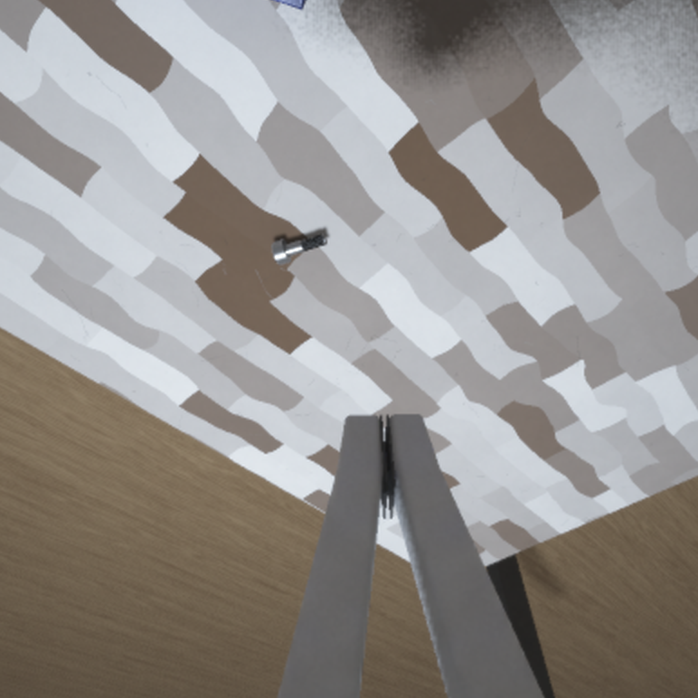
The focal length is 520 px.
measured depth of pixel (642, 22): 267 mm
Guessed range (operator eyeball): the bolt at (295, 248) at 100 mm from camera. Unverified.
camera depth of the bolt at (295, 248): 333 mm
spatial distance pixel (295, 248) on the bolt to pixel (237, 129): 76 mm
